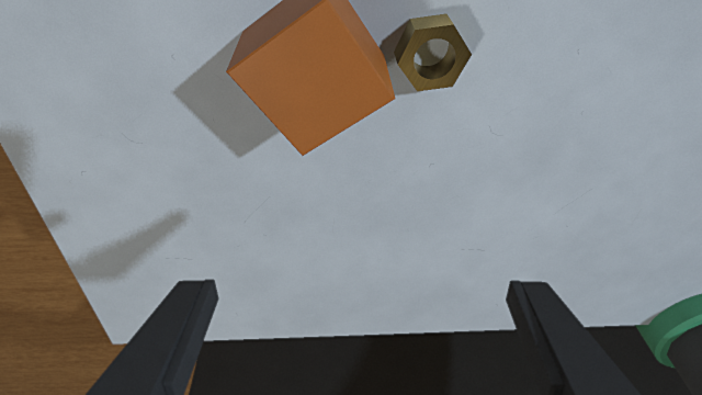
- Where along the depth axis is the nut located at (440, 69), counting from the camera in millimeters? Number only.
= 238
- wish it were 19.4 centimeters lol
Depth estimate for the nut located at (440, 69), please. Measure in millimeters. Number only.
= 238
